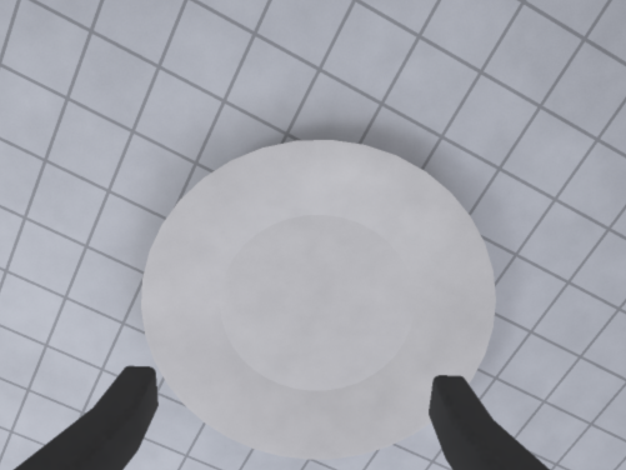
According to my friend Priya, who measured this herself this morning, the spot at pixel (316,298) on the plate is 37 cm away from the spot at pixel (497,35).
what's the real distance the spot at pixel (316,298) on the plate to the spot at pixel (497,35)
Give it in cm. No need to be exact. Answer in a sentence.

Measured in 3D, the distance from the spot at pixel (316,298) on the plate to the spot at pixel (497,35) is 37 cm.

